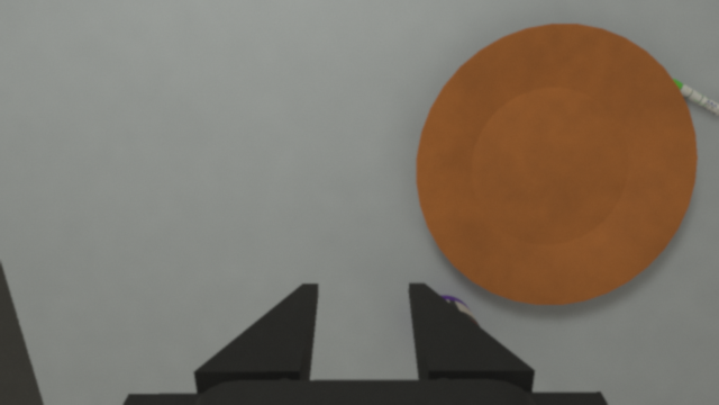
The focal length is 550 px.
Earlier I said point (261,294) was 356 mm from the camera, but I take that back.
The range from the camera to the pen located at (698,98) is 531 mm.
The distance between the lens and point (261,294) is 565 mm.
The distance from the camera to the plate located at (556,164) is 545 mm.
